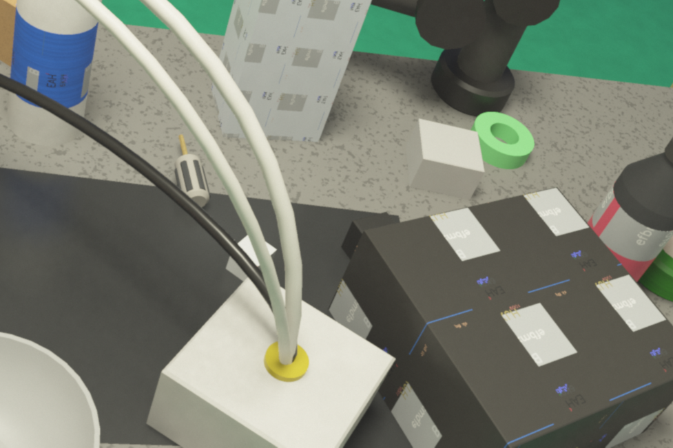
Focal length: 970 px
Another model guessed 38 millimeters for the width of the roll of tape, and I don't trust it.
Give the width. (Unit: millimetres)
62 millimeters
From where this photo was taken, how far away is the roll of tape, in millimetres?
1002 millimeters
